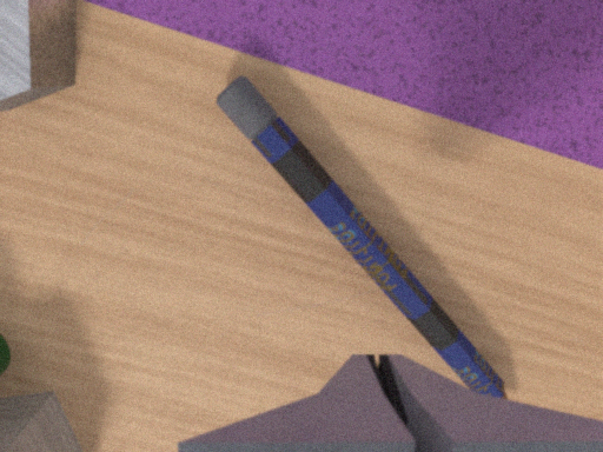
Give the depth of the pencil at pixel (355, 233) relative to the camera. around 12.2 cm
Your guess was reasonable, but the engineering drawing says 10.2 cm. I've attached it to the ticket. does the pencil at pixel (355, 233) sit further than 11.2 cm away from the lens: no
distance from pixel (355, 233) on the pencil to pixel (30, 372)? around 10.9 cm
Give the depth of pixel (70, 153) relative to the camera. around 10.6 cm
